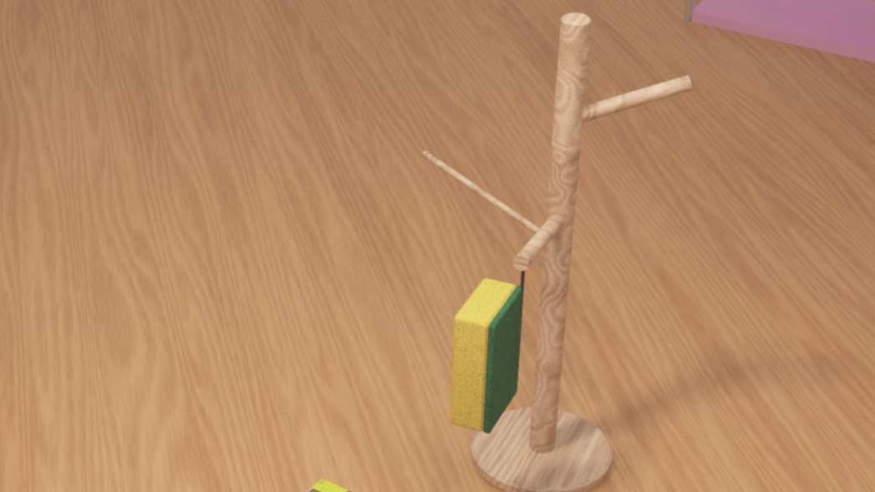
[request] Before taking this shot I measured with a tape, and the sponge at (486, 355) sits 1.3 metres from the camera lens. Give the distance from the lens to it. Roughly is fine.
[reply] 1.3 metres
